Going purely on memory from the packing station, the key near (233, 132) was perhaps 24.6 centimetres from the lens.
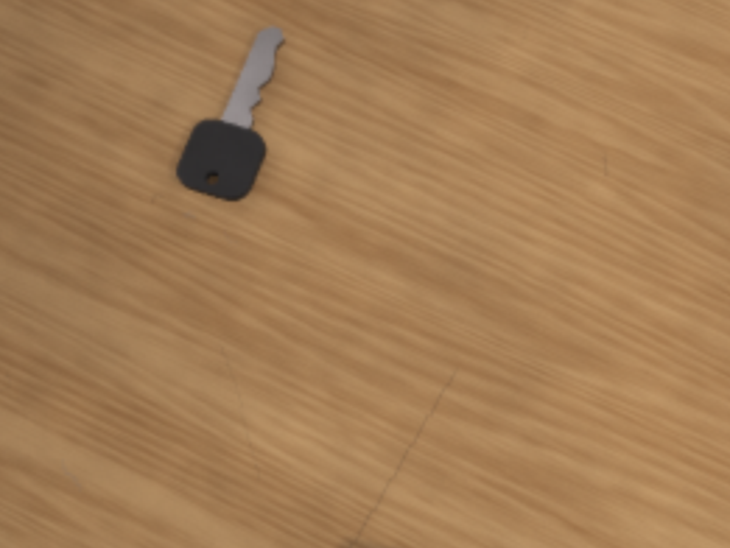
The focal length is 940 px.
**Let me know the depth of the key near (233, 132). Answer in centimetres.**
about 28 centimetres

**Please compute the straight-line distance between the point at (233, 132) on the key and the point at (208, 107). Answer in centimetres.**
about 1.3 centimetres

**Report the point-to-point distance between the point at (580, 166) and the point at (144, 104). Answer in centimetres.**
about 13 centimetres

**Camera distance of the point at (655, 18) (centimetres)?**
about 27.9 centimetres

